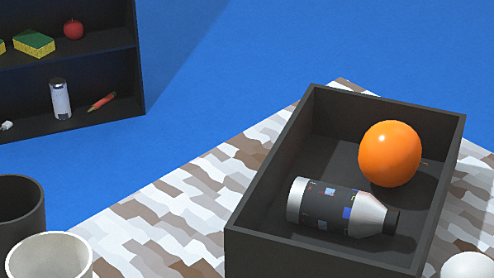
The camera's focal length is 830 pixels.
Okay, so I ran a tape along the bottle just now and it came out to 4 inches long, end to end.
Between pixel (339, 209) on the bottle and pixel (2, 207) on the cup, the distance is 11 inches.
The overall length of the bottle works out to 4 inches.
